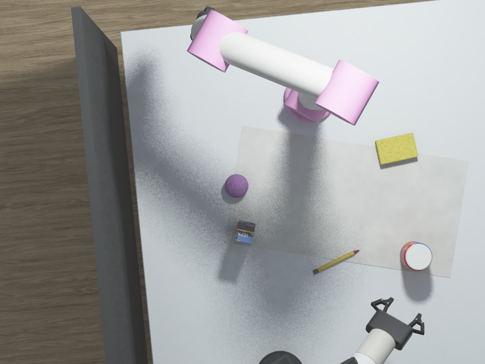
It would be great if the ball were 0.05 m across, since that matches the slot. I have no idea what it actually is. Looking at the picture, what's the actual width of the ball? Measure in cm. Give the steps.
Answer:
Distance from the camera ≈ 473.8 cm
Opposite edges: (228, 177), (244, 194)
Apparent span = √((244 − 228)² + (194 − 177)²) = 23 px
Focal length ≈ 2000 px
Real span = distance from the camera × apparent span ÷ focal length = 473.8 × 23 ÷ 2000 = 5.4 cm
